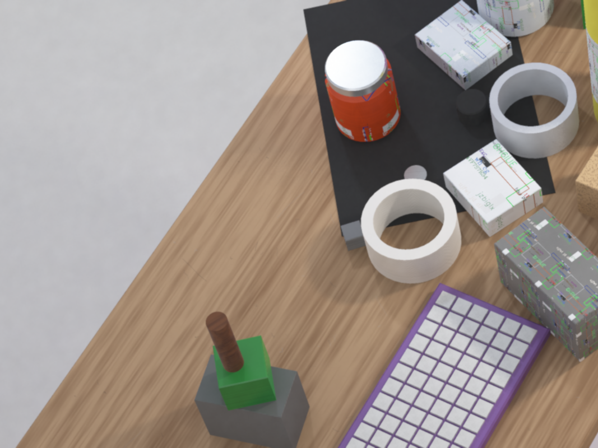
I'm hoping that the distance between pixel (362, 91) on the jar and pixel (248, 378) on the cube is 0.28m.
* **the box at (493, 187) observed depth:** 2.27m.
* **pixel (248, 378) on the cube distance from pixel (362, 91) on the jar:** 0.38m.
